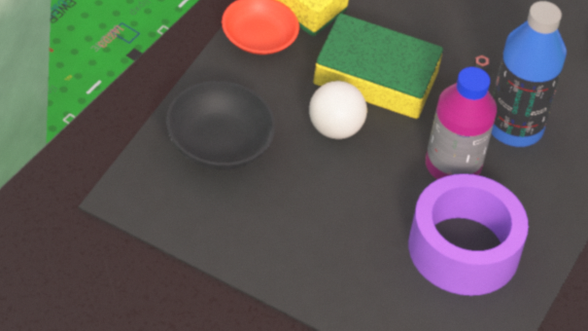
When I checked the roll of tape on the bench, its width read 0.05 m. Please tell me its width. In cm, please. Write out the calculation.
Actual span ≈ 5.0 cm, as given
Answer: 5.0 cm
